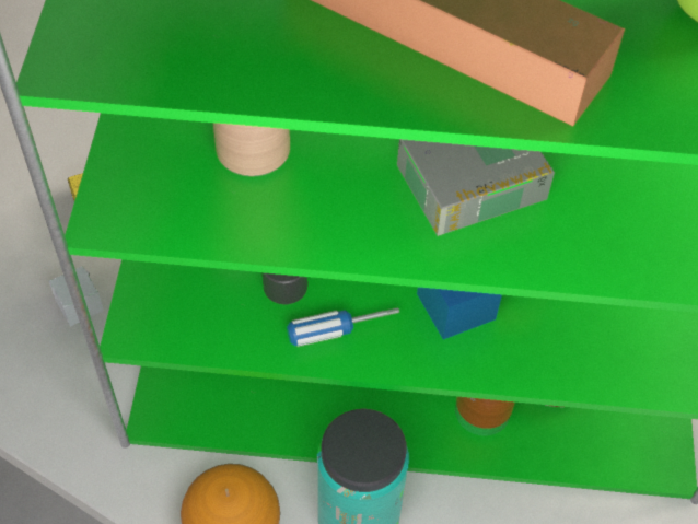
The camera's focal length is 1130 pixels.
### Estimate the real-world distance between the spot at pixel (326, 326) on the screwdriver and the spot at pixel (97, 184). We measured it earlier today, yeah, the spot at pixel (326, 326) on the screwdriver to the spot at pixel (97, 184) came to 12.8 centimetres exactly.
12.8 centimetres, going by the figure you gave.

